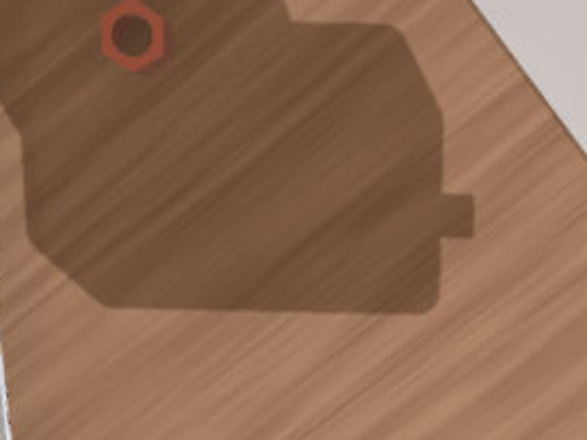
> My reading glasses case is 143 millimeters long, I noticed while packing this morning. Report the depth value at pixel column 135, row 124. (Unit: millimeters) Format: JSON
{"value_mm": 291}
